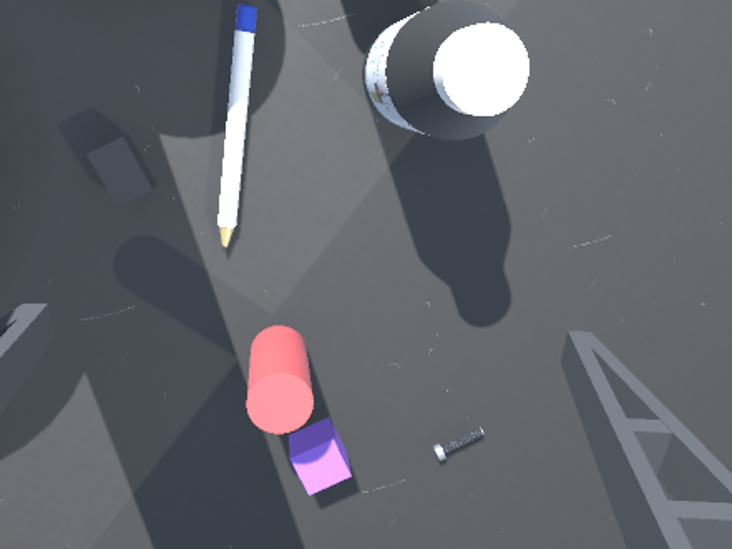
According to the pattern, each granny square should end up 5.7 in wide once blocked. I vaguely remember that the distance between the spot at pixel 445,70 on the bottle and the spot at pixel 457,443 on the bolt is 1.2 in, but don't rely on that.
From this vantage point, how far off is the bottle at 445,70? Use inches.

around 8.7 in

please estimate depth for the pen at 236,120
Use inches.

around 12.7 in

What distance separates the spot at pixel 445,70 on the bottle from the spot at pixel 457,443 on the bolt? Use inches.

around 9.5 in

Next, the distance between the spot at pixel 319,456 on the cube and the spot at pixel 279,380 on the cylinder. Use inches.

around 3 in

